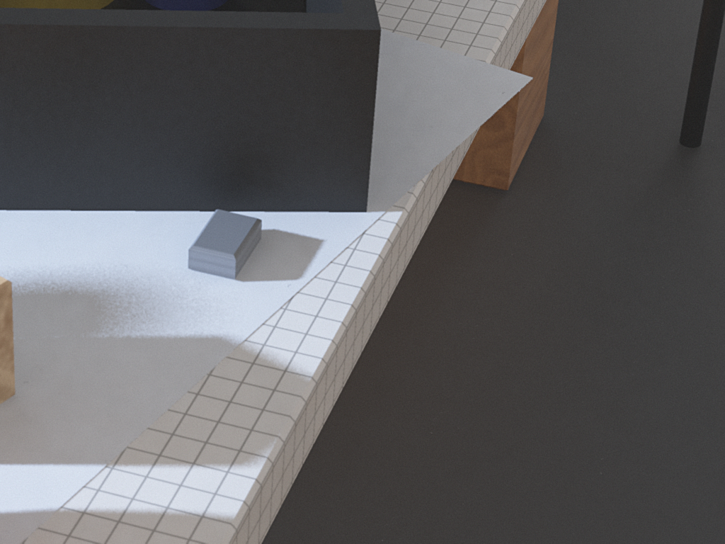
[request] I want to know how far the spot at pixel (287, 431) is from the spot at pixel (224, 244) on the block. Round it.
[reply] 9cm.
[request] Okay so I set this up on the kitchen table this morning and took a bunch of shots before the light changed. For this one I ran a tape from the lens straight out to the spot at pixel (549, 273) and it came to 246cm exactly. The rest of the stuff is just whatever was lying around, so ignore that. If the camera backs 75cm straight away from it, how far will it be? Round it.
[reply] 321cm.
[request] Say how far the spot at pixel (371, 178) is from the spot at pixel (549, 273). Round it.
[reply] 167cm.
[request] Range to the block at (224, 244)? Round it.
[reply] 74cm.
